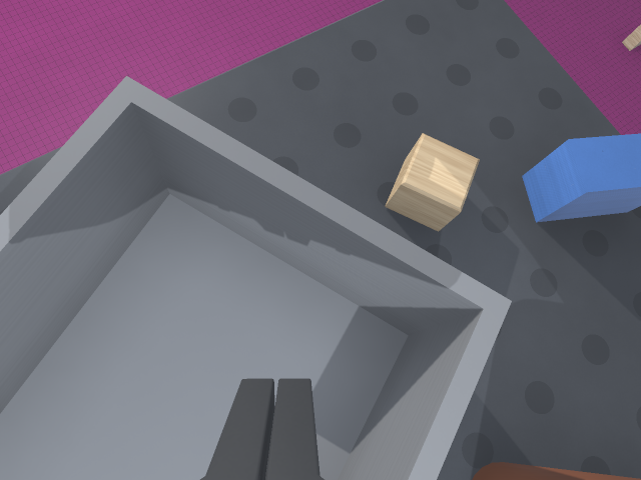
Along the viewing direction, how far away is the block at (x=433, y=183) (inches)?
roughly 9 inches

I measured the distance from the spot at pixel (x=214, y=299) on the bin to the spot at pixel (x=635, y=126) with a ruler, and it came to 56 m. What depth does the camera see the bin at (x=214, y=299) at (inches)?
roughly 9 inches

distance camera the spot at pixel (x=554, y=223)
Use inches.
roughly 11 inches

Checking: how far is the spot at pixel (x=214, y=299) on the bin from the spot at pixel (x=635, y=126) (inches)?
I think there's been a mix-up: it looks like 56 inches, not 56 m.

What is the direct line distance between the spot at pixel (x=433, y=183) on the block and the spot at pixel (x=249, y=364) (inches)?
roughly 5 inches

